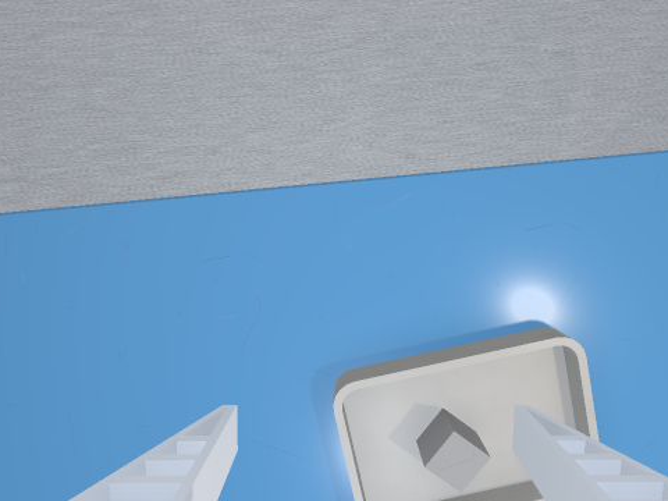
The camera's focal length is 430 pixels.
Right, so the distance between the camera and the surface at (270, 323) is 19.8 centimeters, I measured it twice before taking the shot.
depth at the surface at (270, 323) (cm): 19.8
